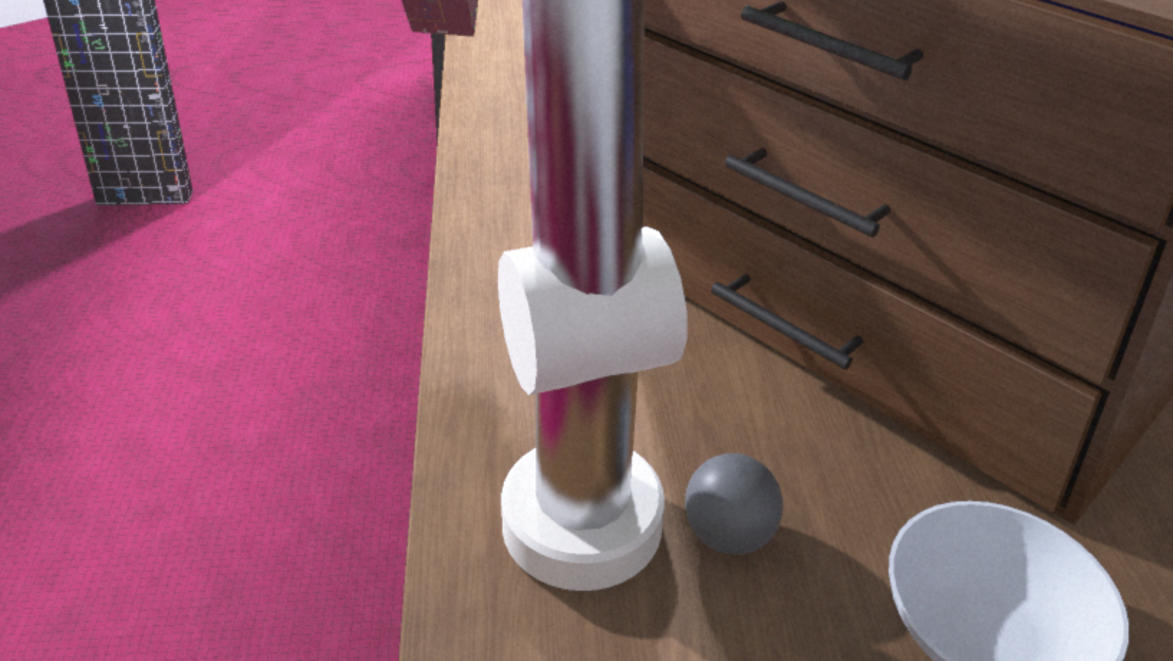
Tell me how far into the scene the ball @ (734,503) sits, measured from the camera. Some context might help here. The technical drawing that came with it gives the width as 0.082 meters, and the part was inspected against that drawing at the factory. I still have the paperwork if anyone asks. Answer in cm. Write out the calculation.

Real size = 8.2 cm, as given
Endpoints: (698, 469), (769, 540)
Size in the image = √((769 − 698)² + (540 − 469)²) = 100 px
Focal length ≈ 1060 px
Depth = focal length × real size / size in the image = 1060 × 8.2 / 100 = 86.9 cm
